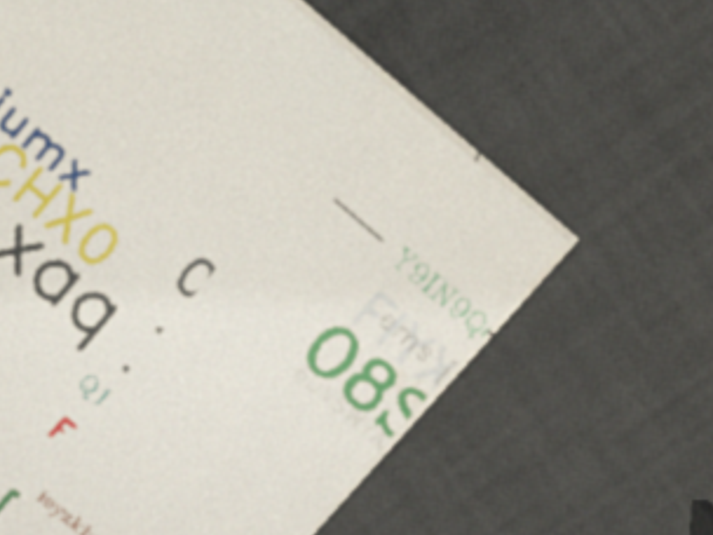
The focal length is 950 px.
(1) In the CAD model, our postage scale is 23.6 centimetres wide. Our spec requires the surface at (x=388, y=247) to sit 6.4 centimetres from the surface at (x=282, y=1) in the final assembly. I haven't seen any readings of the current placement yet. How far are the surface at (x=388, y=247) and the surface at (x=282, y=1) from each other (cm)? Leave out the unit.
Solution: 2.1
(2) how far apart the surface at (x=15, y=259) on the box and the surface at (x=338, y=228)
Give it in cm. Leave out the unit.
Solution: 2.6
